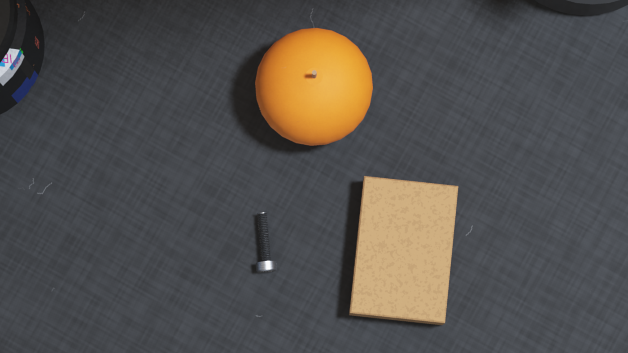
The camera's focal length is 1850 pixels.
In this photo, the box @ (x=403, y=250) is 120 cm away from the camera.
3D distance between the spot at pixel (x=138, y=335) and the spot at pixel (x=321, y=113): 19 cm
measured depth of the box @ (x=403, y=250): 120 cm
